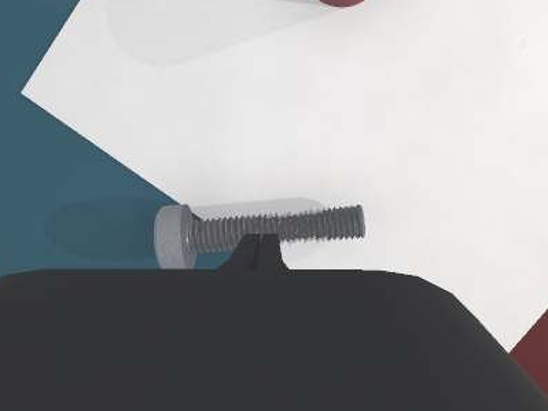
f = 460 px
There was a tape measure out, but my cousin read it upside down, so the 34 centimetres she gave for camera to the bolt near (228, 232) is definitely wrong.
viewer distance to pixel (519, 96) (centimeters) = 26
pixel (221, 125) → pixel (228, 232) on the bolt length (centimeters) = 6
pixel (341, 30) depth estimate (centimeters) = 25
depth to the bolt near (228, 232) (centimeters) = 25
